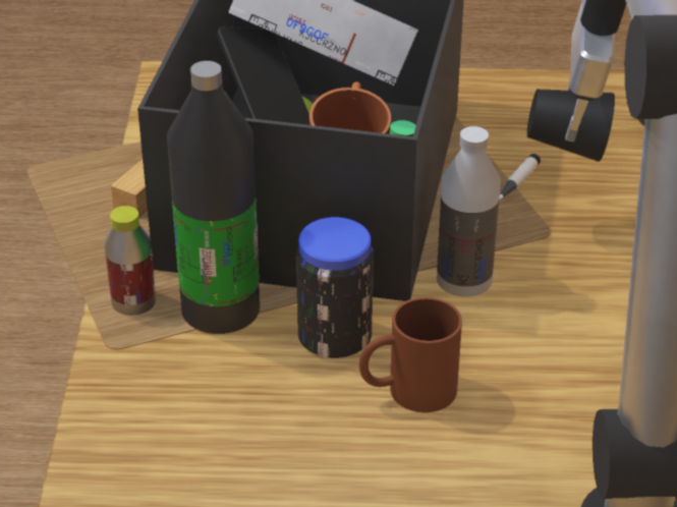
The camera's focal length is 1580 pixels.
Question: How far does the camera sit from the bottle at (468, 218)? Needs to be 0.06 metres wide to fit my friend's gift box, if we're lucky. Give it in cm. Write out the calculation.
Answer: True size: about 6.2 cm
Endpoints: (440, 209), (497, 214)
Size in the image = sqrt((497 - 440)^2 + (214 - 209)^2) = 57 px
Distance = focal length * true size / size in the image = 1580 * 6.2 / 57 = 171.9 cm
